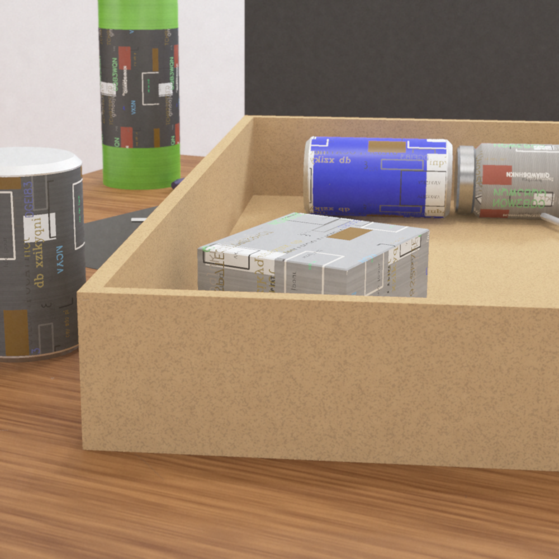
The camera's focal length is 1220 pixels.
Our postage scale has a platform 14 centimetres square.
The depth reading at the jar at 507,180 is 100 centimetres.
